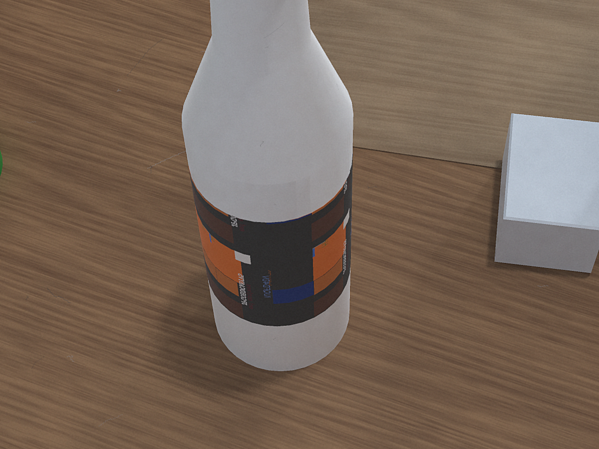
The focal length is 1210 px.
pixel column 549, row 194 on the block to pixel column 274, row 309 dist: 5 in
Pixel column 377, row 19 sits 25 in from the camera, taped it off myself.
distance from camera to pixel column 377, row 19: 25 in
